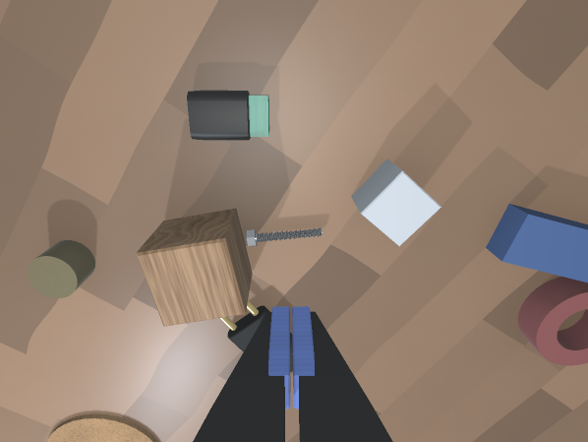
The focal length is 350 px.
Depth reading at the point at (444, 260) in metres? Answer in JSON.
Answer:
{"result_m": 0.226}
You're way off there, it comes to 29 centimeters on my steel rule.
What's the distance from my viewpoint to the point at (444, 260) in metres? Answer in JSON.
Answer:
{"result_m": 0.29}
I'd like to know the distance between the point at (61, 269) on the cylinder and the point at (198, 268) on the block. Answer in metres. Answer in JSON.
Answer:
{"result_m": 0.114}
